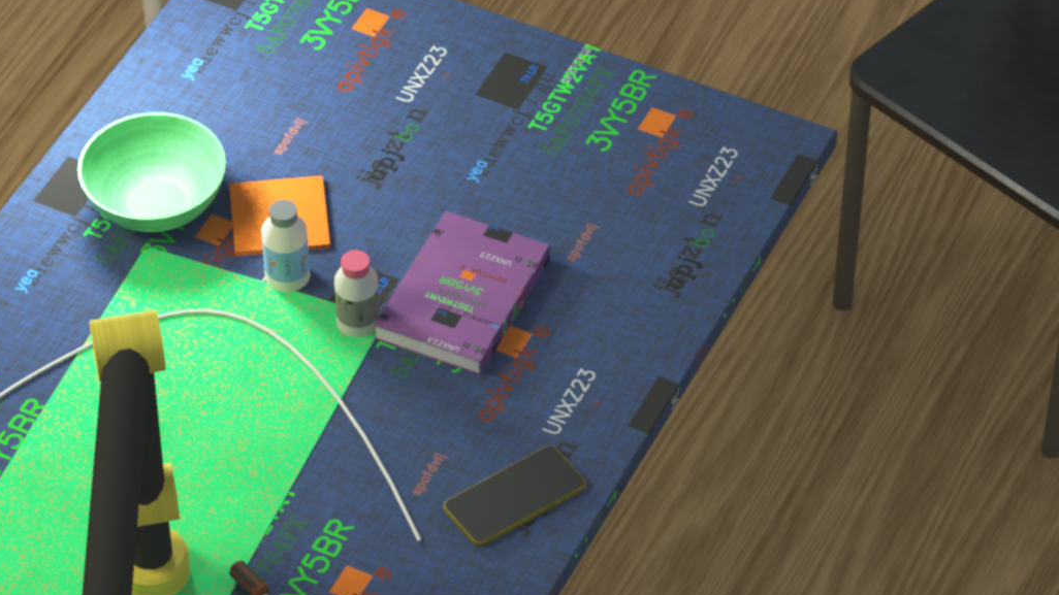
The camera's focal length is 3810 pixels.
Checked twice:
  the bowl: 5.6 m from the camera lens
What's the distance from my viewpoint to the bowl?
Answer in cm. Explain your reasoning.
Distance from the camera ≈ 560.0 cm (from the question)
So the depth is 560.0 cm.
